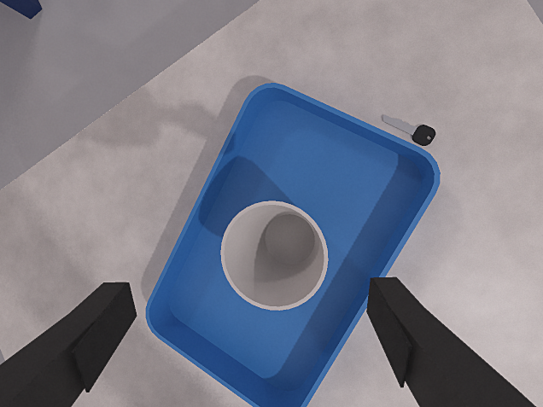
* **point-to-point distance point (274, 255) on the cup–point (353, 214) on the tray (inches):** 3.7
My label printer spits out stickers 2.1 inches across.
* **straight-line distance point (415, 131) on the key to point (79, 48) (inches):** 59.6
